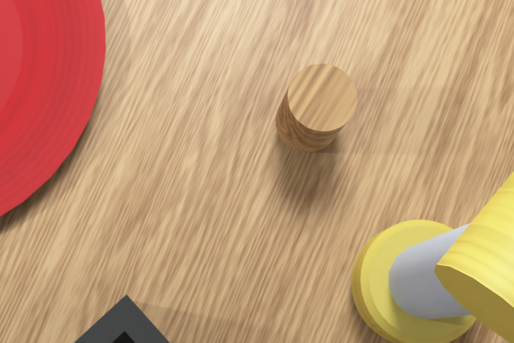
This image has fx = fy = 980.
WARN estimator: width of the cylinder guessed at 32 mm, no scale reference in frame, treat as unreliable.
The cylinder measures 36 mm across.
